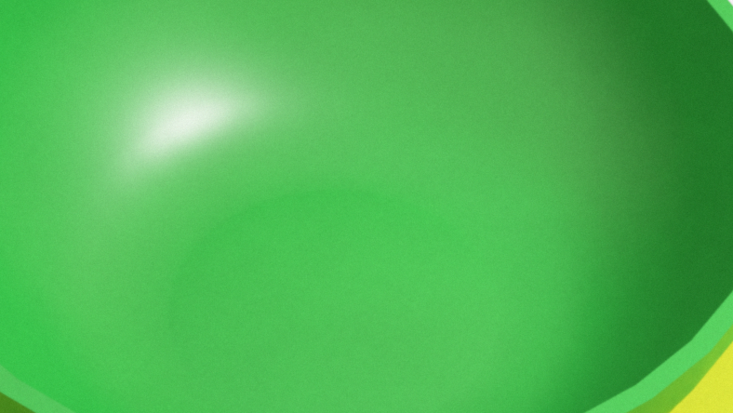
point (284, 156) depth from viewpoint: 0.421 metres
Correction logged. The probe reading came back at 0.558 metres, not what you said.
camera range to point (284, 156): 0.558 metres
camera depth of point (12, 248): 0.52 metres
